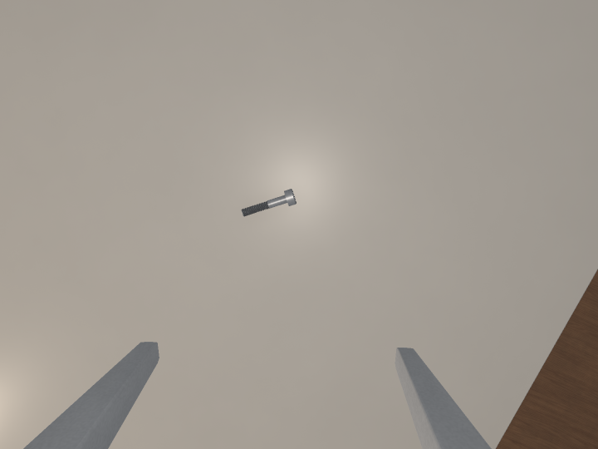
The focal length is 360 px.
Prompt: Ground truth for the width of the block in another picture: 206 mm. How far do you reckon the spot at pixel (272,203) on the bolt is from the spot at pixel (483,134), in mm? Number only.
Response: 155

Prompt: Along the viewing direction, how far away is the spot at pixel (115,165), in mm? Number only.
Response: 261

